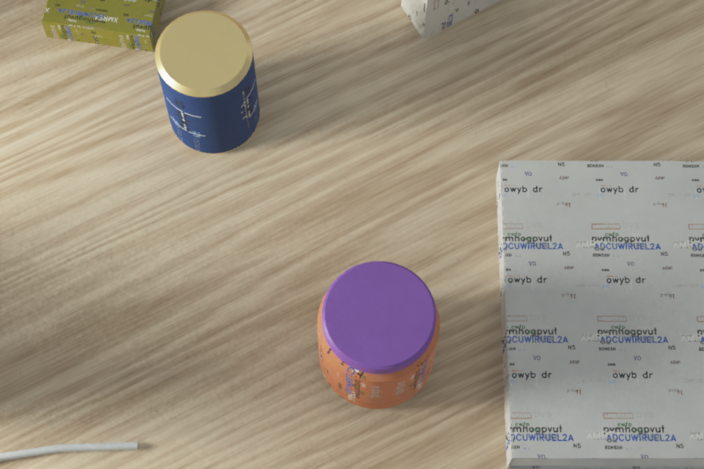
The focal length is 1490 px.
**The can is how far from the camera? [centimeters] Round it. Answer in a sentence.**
The can has a depth from the camera of 112 centimeters.

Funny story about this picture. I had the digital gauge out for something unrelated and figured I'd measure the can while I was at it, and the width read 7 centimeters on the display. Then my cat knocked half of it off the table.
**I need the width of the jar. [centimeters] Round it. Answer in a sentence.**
Measured across, the jar comes to 8 centimeters.

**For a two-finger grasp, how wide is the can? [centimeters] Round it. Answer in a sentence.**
Edge to edge, the can spans 7 centimeters.

